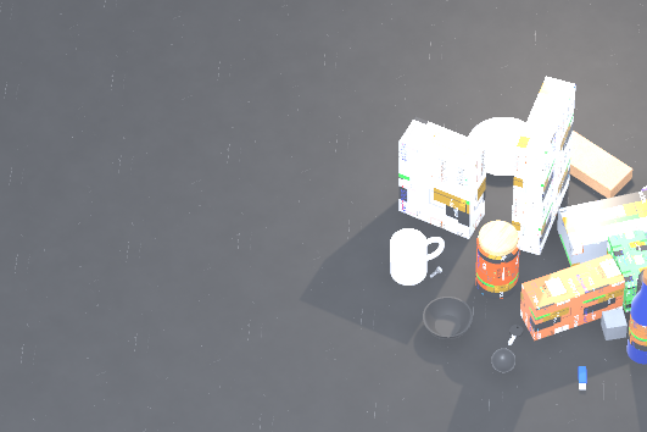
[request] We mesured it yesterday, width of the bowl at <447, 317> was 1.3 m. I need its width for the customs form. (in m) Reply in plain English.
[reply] It looks closer to 0.09 m, so I'd double-check that 1.3 m.
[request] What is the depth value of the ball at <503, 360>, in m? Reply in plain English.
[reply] The depth is 5.39 m.
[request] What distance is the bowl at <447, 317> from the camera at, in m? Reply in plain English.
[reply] It's about 5.49 m away.
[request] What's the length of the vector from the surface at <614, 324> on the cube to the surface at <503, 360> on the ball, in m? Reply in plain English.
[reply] About 0.21 m.
